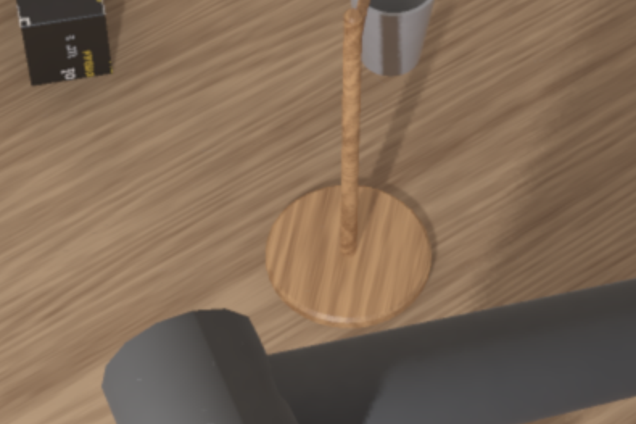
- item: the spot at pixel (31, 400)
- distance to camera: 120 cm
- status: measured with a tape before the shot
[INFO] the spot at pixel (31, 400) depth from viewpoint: 120 cm.
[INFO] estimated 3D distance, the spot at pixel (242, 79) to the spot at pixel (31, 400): 25 cm.
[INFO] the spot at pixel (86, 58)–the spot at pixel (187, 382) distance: 61 cm.
